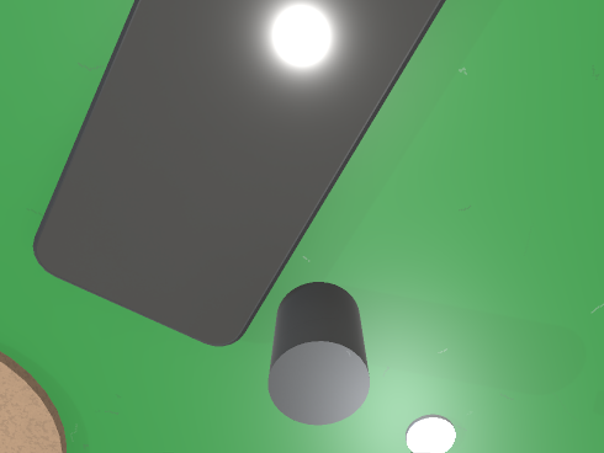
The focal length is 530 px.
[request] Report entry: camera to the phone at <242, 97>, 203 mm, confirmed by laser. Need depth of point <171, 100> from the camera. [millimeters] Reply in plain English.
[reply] 204 mm.
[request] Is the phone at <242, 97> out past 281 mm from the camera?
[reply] No
